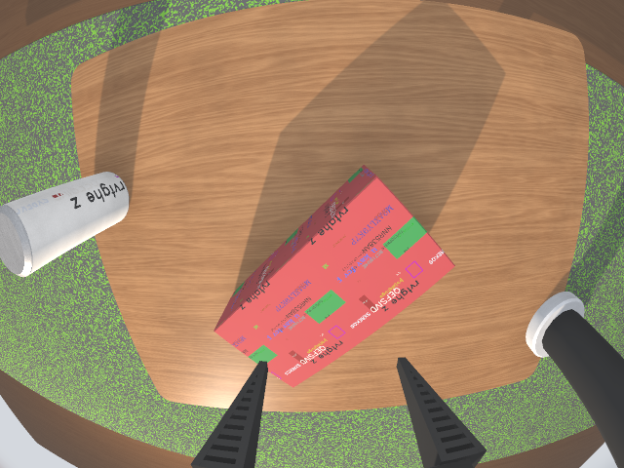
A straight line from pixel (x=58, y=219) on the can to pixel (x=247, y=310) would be 15.7 centimeters long.
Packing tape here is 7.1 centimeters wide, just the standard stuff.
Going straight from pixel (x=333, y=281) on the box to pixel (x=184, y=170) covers 16.1 centimeters.
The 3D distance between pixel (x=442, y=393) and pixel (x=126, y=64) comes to 51.2 centimeters.
